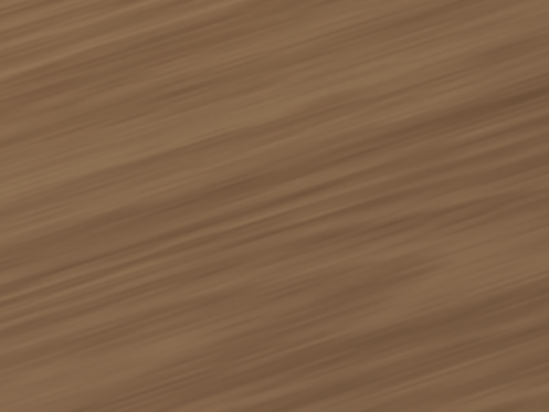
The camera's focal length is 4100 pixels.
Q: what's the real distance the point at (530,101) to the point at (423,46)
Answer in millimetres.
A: 16
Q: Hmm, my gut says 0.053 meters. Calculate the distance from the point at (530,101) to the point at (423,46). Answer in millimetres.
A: 16
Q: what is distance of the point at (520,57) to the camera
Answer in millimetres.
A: 510
